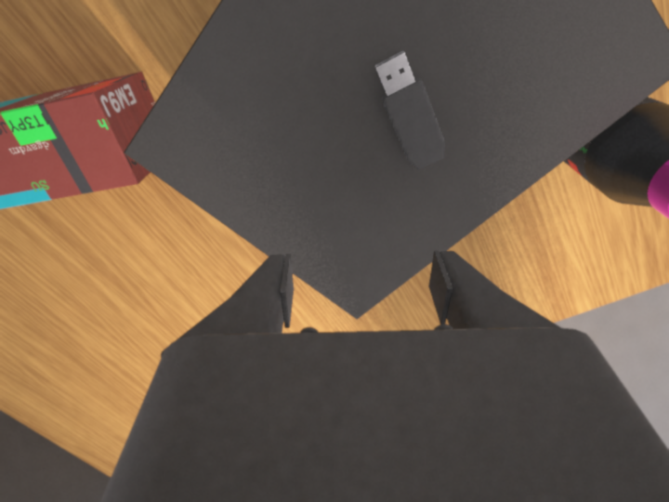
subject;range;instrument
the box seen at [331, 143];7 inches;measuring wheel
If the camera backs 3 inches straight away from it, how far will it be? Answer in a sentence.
It works out to 10 inches.
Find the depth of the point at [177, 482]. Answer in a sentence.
That's 2.7 inches.
